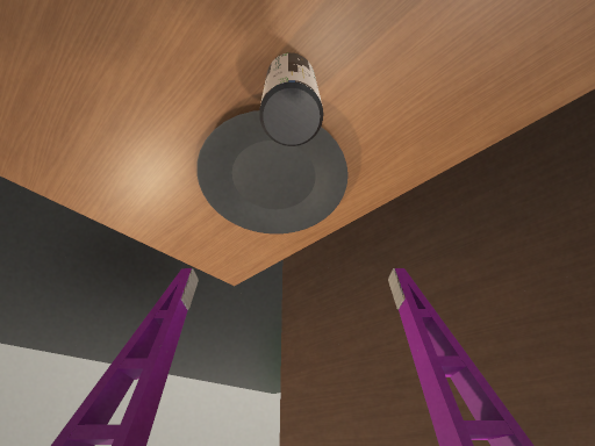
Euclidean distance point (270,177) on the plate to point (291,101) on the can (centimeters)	21.2
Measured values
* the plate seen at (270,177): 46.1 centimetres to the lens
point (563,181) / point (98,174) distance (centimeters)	92.6
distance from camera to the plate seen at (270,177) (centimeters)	46.1
